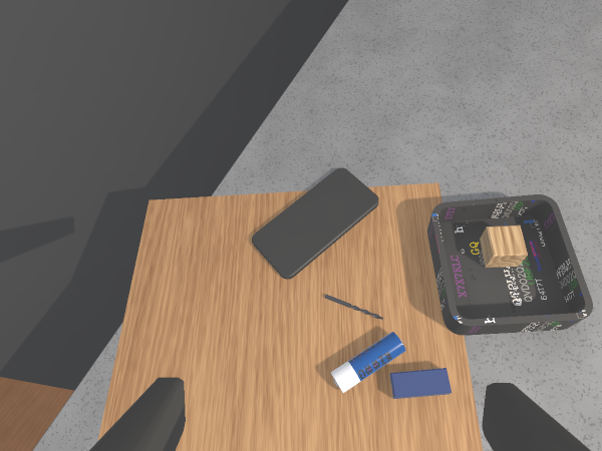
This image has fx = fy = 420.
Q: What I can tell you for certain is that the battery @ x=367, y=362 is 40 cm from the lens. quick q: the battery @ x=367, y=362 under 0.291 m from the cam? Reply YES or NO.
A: NO
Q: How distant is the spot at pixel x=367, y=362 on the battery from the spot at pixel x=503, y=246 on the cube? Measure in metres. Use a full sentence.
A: The 3D distance between the spot at pixel x=503, y=246 on the cube and the spot at pixel x=367, y=362 on the battery comes to 0.177 m.
